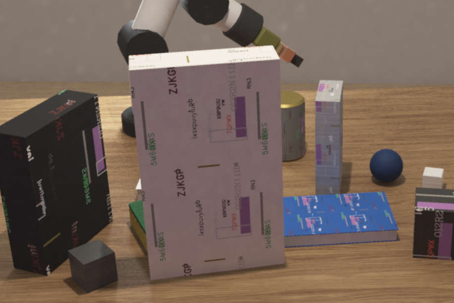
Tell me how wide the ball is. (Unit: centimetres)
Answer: 5.5
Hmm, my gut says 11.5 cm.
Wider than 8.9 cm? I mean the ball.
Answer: no
